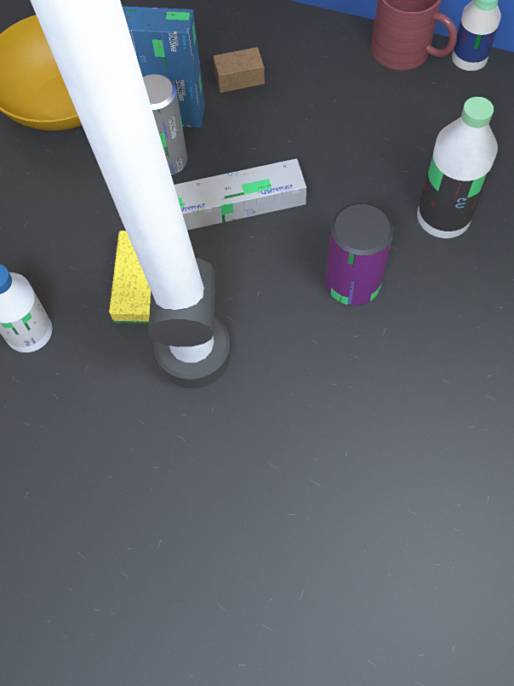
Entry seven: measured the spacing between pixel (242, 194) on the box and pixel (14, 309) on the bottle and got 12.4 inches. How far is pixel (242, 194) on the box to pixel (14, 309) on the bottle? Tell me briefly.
No need to estimate: it's 12.4 inches.

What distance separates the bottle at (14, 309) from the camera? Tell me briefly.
The camera is 35 inches from the bottle at (14, 309).

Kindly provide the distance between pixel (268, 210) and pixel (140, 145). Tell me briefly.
Straight line: 18.6 inches.

